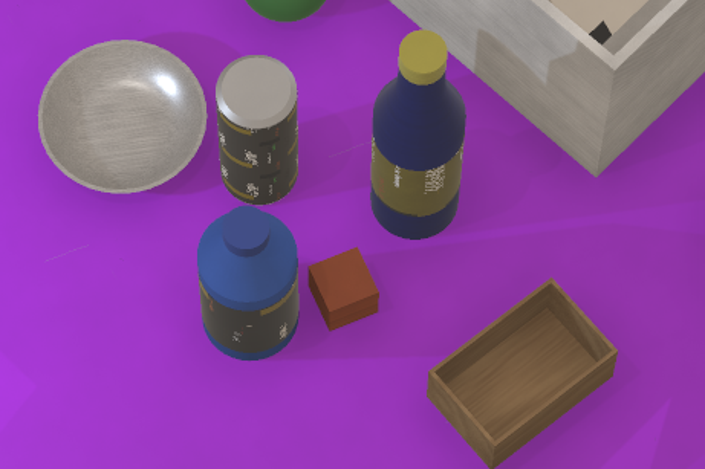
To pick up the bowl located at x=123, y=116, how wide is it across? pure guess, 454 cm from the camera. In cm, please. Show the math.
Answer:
Distance ≈ 239.9 cm
Edge pixels: (38, 116), (205, 116)
Size in pixels = 205 - 38 = 167 px
Focal length ≈ 3520 px
Real size = distance · size in pixels / focal length = 239.9 · 167 / 3520 = 11.4 cm
